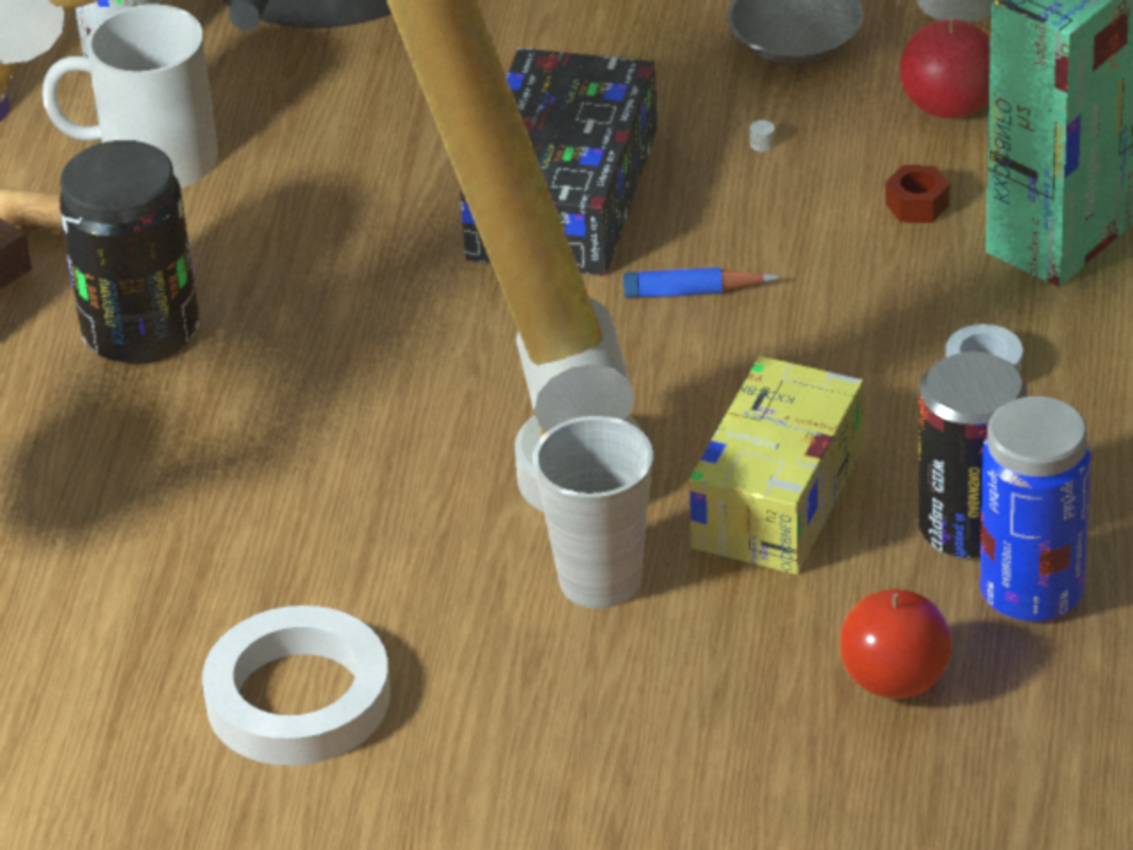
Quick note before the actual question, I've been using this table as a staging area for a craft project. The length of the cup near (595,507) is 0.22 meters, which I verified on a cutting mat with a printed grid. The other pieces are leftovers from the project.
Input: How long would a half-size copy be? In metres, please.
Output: 0.11
